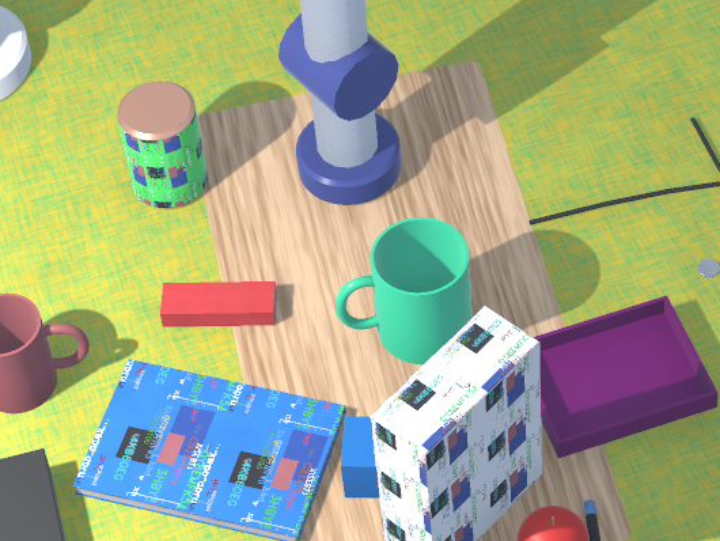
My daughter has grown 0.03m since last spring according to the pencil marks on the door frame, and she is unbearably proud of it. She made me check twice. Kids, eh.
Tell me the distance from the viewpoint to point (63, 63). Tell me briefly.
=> Close to 2.49m.
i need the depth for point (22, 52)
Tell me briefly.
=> It's 2.46m away.
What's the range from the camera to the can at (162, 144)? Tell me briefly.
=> Close to 2.28m.
